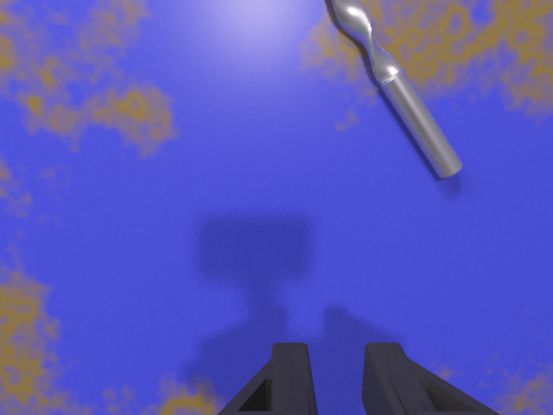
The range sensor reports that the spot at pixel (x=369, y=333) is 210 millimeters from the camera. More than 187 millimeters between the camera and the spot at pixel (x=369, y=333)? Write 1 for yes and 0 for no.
1
